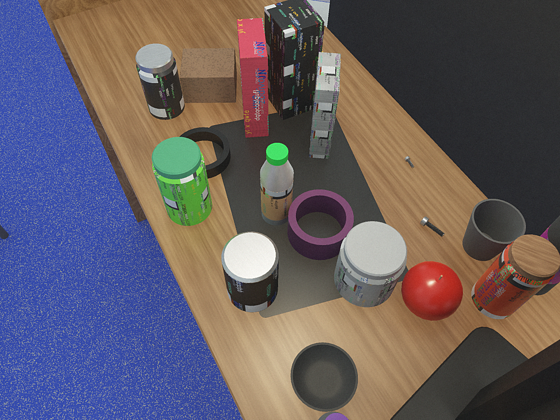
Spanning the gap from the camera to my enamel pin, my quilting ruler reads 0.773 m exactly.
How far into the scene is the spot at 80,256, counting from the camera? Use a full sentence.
The spot at 80,256 sits 1.665 m from the camera.
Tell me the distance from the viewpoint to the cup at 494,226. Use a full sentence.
The camera is separated from the cup at 494,226 by 0.749 m.
